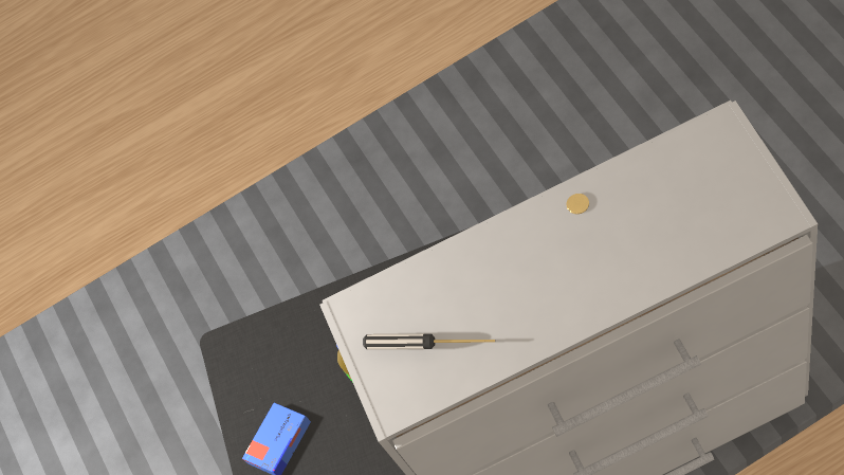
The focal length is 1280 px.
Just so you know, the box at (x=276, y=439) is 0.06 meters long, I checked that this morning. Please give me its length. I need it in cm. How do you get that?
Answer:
Real size = 6.0 cm (from the question)
So the length is 6.0 cm.
